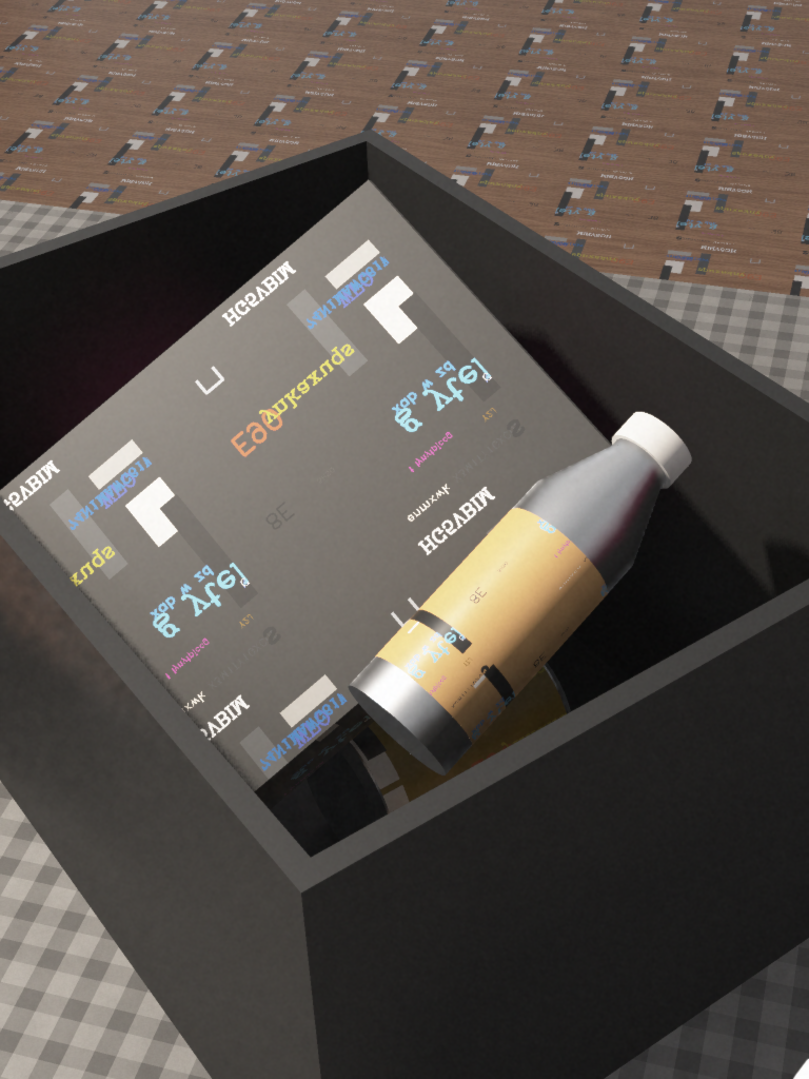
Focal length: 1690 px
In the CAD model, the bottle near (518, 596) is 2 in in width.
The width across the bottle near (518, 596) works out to 2 in.
